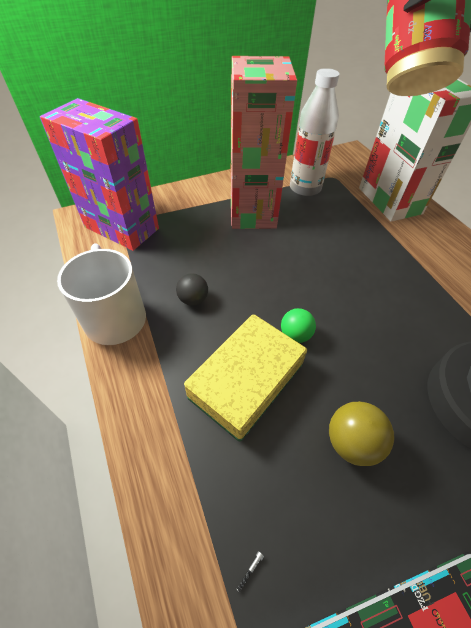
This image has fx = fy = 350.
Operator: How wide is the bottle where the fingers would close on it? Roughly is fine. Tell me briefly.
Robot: roughly 5 centimetres
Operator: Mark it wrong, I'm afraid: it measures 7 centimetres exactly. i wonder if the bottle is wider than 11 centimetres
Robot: No
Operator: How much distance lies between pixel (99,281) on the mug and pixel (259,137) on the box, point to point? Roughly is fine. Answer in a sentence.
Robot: It comes to 34 centimetres.
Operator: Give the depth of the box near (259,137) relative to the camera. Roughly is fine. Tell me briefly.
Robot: 56 centimetres from the camera.
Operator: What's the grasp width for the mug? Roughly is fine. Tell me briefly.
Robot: 10 centimetres wide.
